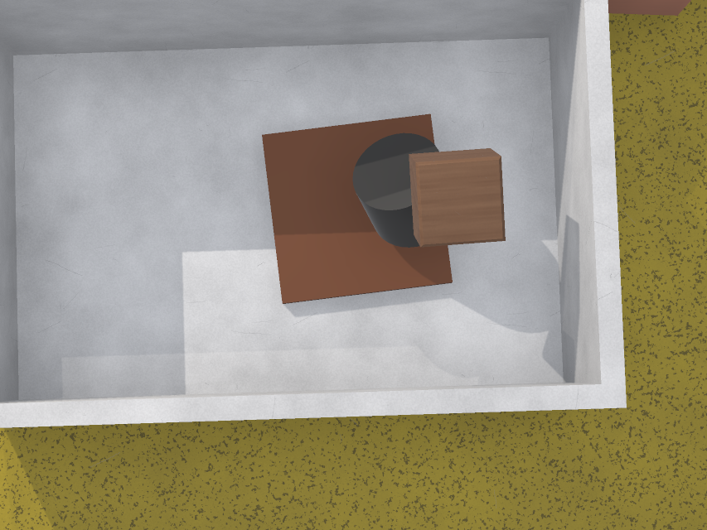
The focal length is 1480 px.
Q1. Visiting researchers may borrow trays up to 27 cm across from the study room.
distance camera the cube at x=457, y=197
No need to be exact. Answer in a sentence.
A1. The camera is 67 cm from the cube at x=457, y=197.

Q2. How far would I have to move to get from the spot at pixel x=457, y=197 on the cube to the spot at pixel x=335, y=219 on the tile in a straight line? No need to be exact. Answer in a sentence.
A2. I'd say 11 cm.

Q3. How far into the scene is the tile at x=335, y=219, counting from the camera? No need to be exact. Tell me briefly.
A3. Around 76 cm.

